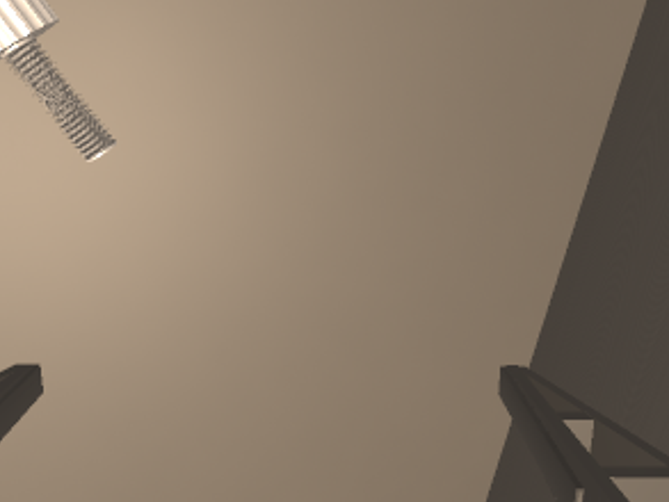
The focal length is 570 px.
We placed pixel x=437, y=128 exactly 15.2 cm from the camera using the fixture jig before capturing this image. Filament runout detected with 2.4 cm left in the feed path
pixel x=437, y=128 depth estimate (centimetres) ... 15.2
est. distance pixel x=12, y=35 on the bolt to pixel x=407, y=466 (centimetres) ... 16.7
